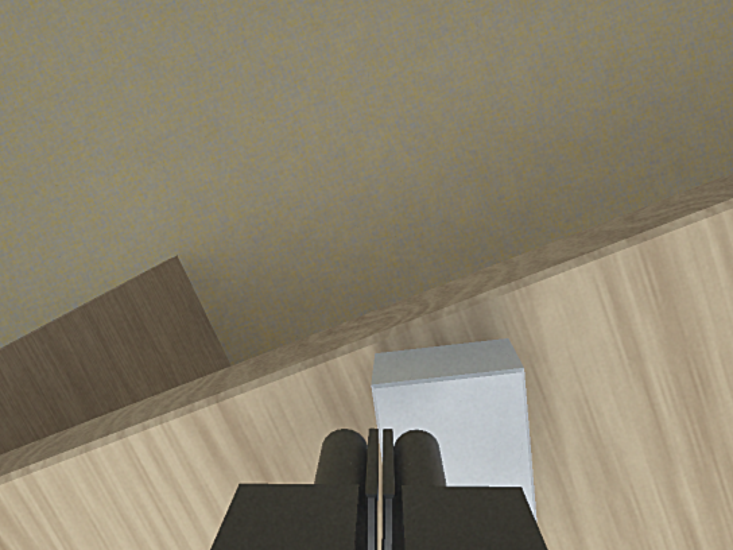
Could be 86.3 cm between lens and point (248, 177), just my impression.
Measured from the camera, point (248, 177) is 98.2 cm away.
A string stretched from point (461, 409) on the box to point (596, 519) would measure 6.8 cm.
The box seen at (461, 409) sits 15.3 cm from the camera.
